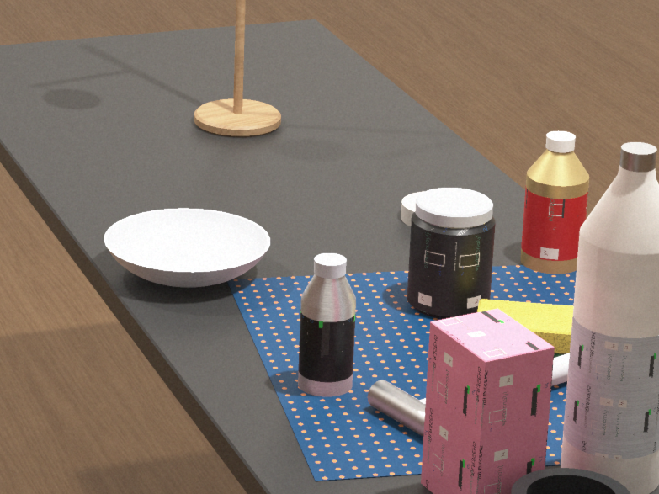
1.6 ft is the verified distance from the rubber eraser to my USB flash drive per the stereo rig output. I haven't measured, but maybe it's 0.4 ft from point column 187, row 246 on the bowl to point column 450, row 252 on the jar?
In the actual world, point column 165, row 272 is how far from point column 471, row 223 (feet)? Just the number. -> 1
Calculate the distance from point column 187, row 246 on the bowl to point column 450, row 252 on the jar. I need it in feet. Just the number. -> 1
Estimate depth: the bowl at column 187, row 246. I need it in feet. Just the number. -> 8.9
